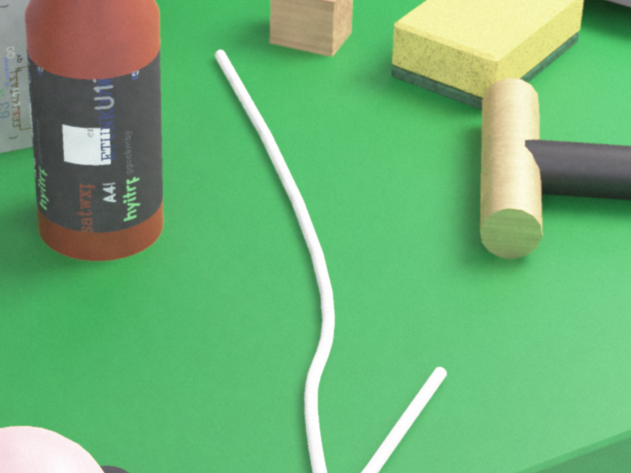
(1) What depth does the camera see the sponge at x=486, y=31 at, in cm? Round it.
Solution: Depth: 97 centimetres.
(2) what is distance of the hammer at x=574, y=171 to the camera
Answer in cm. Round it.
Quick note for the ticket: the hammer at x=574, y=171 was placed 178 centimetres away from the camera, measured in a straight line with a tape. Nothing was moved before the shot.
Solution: The camera is 178 centimetres from the hammer at x=574, y=171.
